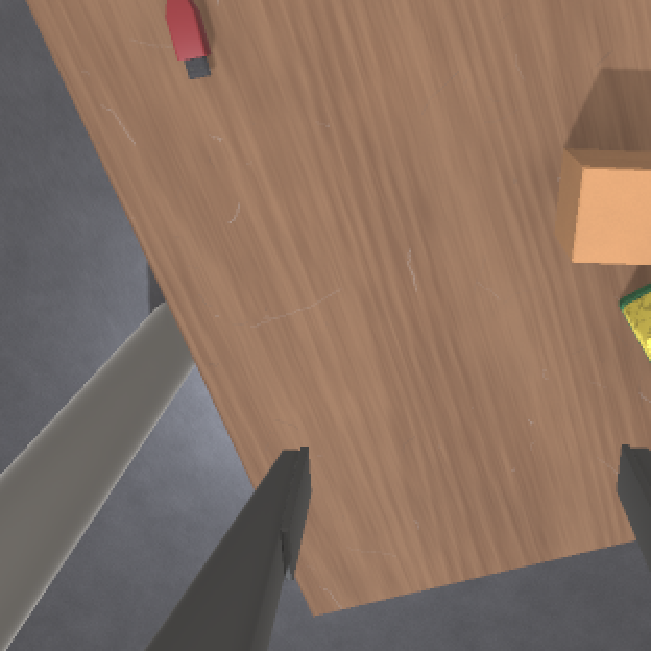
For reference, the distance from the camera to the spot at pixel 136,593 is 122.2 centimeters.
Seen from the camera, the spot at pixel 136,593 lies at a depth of 122.2 centimeters.
